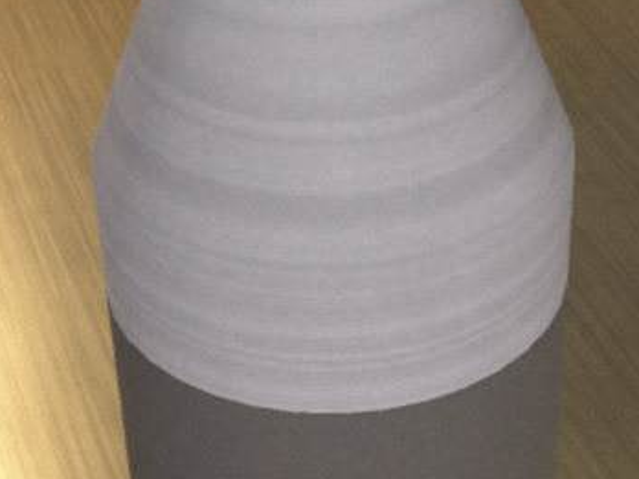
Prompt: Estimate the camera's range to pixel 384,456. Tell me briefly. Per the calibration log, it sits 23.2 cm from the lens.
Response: Depth: 23.2 cm.

